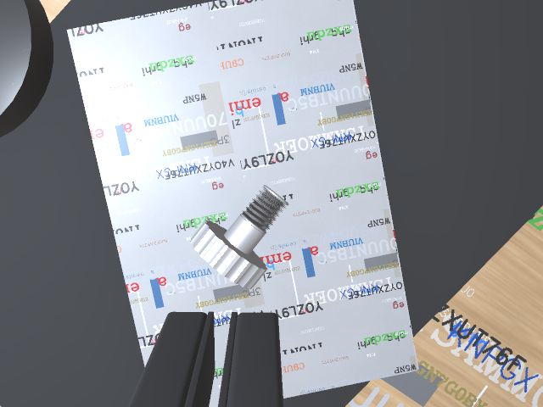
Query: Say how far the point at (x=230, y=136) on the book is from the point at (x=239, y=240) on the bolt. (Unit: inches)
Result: Roughly 2.3 inches.
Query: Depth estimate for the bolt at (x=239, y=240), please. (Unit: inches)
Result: Roughly 8.1 inches.
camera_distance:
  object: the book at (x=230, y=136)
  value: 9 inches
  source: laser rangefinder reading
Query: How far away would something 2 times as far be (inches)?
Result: 18 inches.
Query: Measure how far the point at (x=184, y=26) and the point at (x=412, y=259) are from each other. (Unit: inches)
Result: Roughly 7.1 inches.
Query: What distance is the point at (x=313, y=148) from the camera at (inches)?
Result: Roughly 9.1 inches.
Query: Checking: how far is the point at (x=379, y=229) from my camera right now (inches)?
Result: Roughly 9.2 inches.
